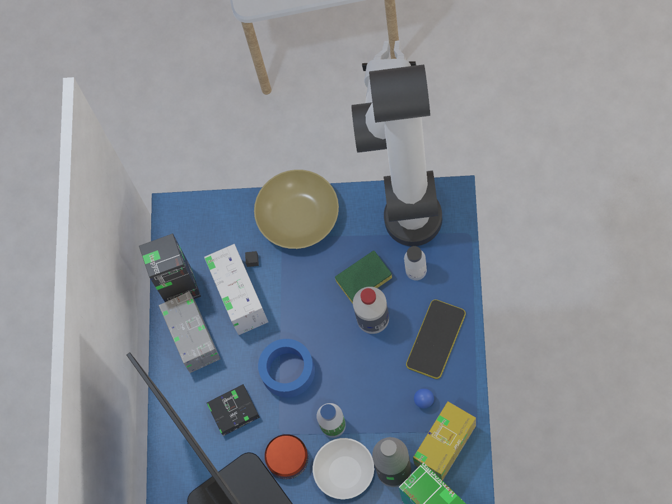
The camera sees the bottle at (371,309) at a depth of 9.8 feet.
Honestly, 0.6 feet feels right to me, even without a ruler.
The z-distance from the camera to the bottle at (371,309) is 9.8 feet.
